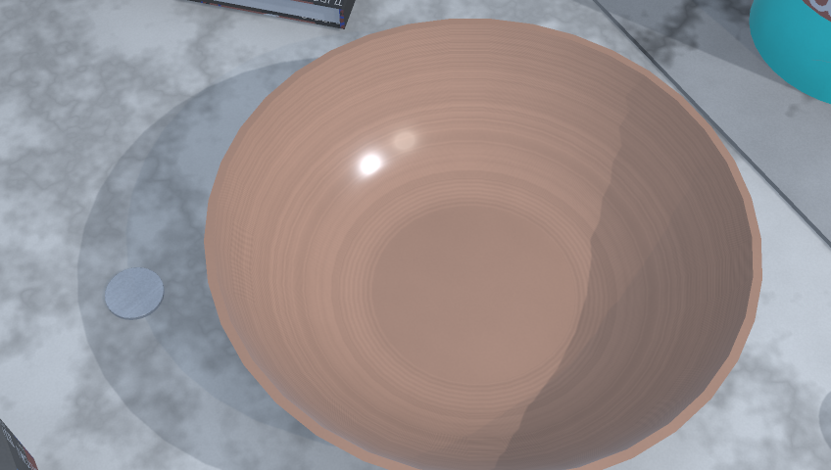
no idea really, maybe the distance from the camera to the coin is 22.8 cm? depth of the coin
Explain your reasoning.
Actual size ≈ 2.1 cm
Edge pixels: (107, 307), (161, 280)
Size in pixels = √((161 − 107)² + (307 − 280)²) = 60 px
Focal length ≈ 1010 px
Depth = focal length × actual size ÷ size in pixels = 1010 × 2.1 ÷ 60 = 35.4 cm
